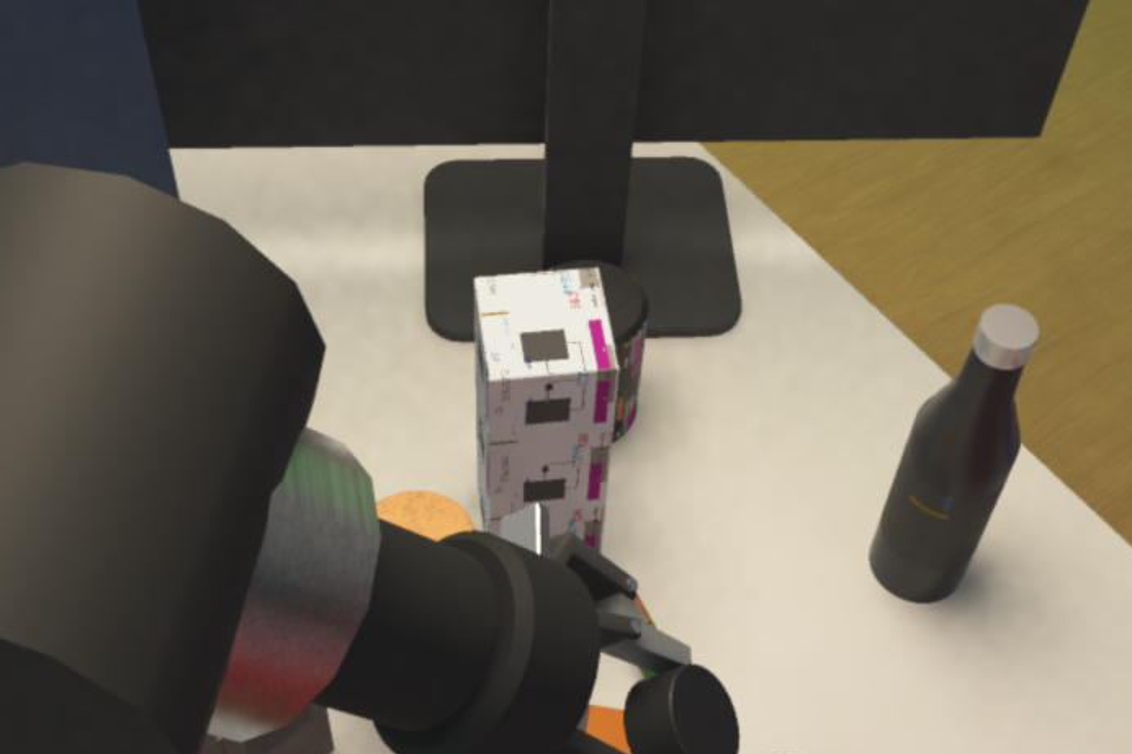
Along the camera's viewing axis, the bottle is 35 inches out.
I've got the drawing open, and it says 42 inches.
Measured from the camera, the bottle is 42 inches away.
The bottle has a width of 2.7 inches.
